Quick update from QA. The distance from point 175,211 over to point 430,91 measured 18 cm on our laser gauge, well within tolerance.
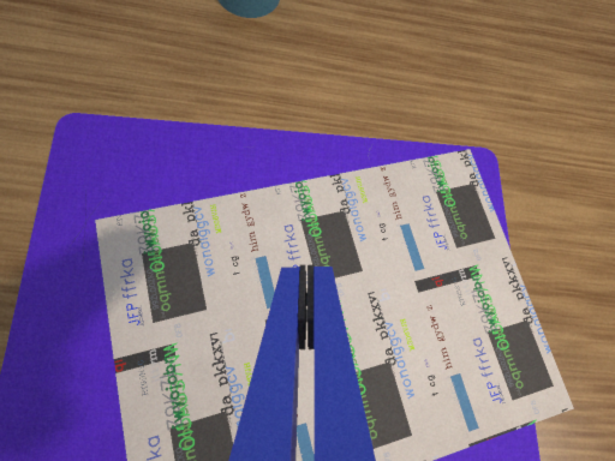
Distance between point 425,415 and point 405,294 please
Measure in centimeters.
6.2
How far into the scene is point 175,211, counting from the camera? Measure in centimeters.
21.2
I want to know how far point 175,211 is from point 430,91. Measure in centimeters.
18
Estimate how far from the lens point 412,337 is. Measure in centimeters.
21
